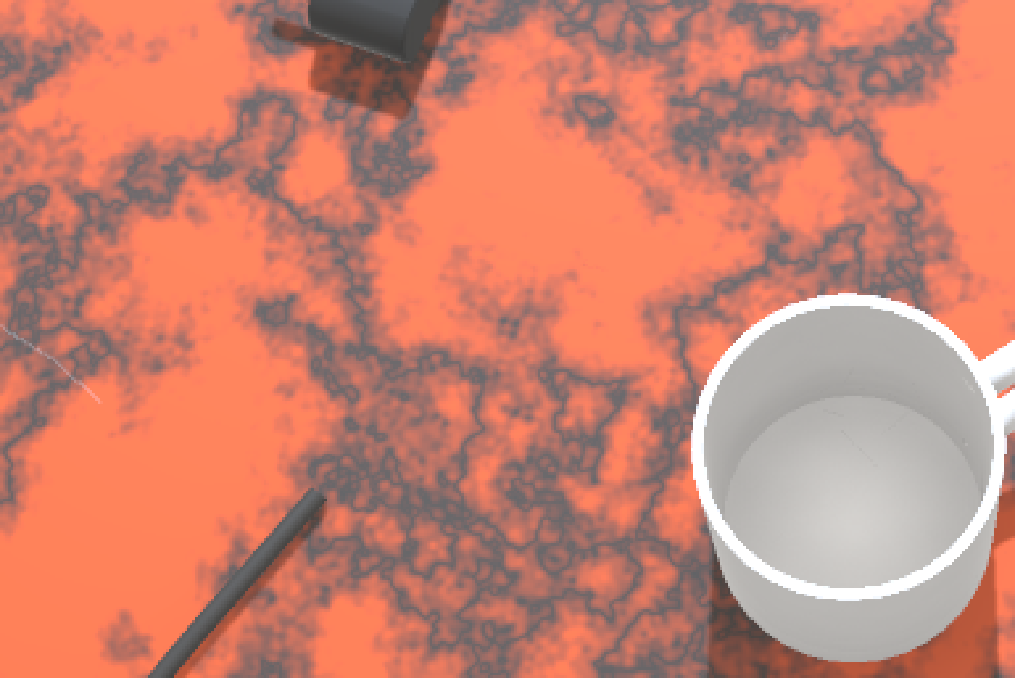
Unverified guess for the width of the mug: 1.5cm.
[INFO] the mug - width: 8.4cm
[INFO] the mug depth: 87.6cm
